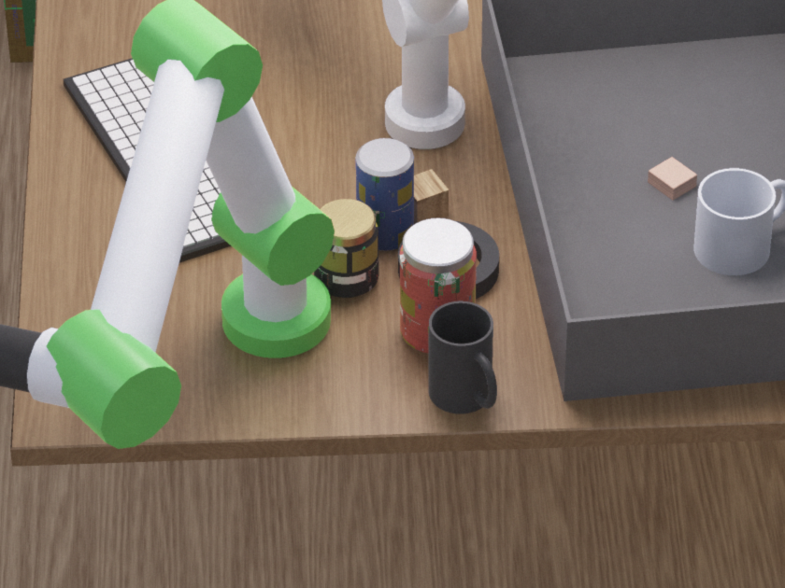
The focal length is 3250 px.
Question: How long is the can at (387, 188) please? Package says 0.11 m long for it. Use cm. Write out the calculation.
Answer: Actual size = 11.0 cm (given)
So the length is 11.0 cm.
